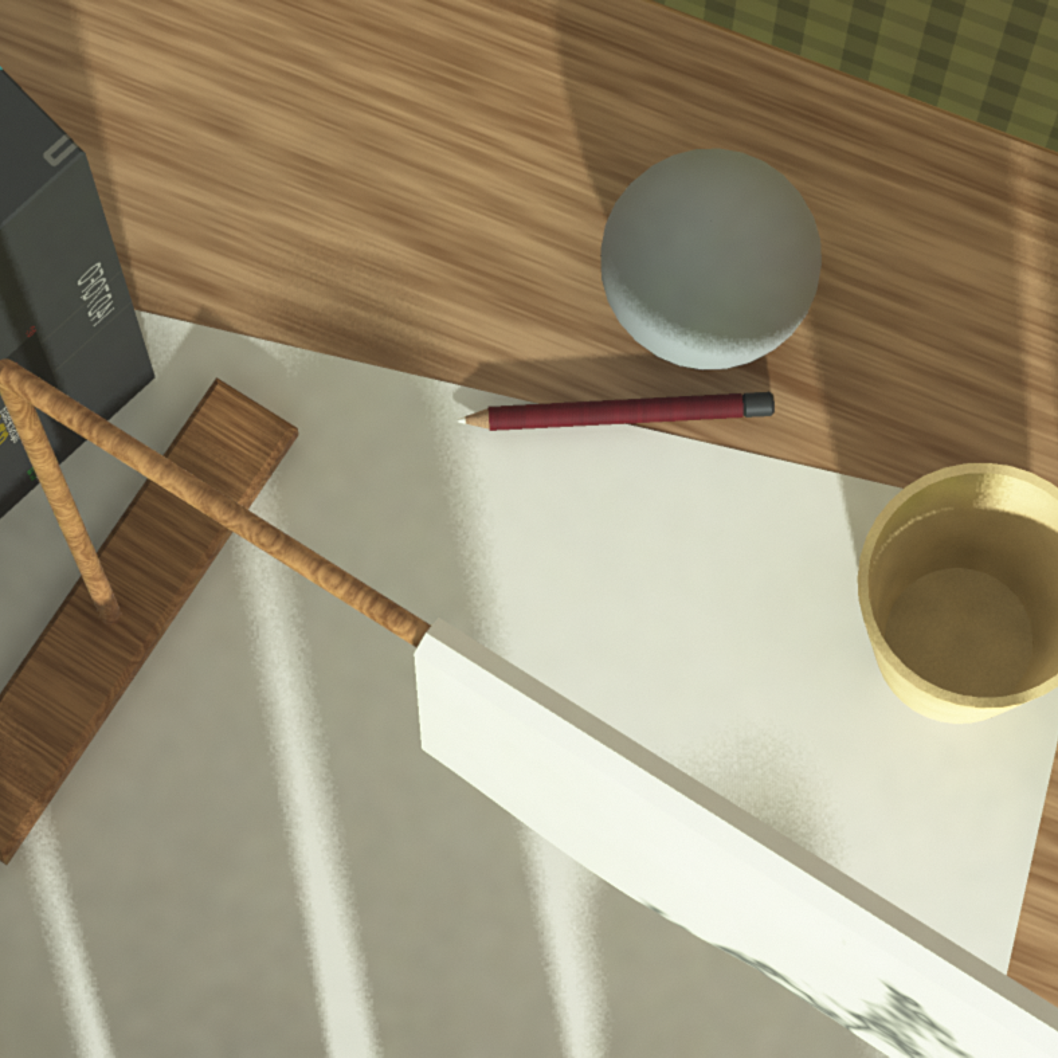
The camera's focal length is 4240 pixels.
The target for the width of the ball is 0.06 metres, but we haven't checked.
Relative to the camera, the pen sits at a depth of 1.3 metres.
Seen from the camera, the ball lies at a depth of 1.25 metres.
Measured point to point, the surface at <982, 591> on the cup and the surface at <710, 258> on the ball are 0.13 metres apart.
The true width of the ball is 0.07 metres.
